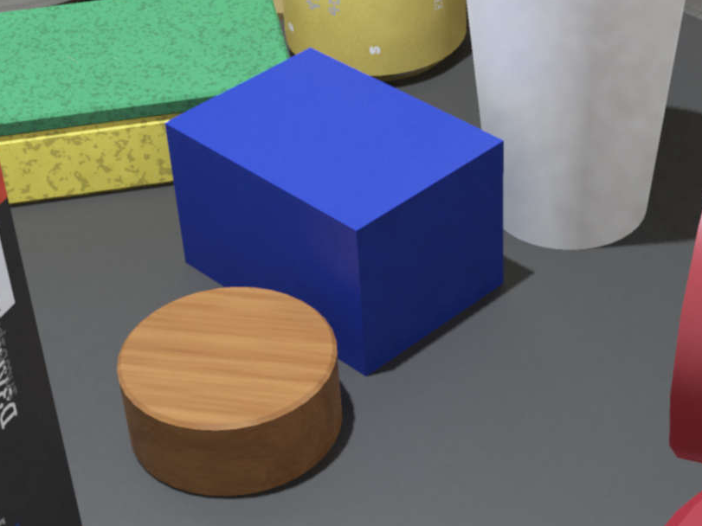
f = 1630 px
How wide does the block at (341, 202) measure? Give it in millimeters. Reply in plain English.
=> Edge to edge, the block at (341, 202) spans 66 millimeters.
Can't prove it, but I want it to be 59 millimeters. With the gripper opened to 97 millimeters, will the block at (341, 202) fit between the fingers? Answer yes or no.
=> Yes
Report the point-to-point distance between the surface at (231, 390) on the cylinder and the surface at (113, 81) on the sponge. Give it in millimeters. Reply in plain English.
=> A straight line from the surface at (231, 390) on the cylinder to the surface at (113, 81) on the sponge would be 145 millimeters long.
